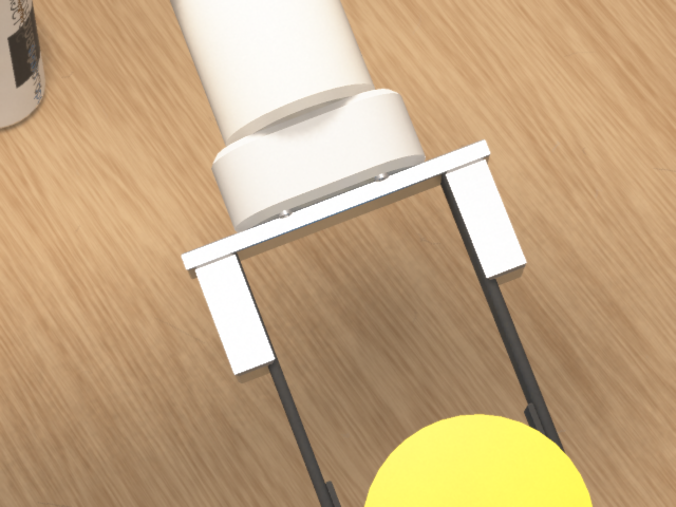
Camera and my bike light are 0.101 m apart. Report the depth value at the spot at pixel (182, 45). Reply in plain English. Relative to the camera, the spot at pixel (182, 45) sits at a depth of 1.256 m.
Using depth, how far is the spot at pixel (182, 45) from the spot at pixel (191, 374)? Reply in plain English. Measured point to point, the spot at pixel (182, 45) and the spot at pixel (191, 374) are 0.191 m apart.
